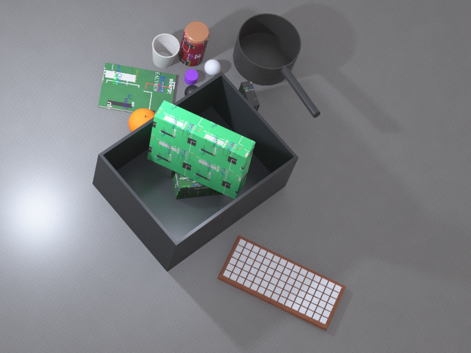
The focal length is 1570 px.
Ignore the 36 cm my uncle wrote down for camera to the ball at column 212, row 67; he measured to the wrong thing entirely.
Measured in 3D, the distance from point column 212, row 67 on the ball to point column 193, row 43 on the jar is 10 cm.
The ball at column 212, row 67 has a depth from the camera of 414 cm.
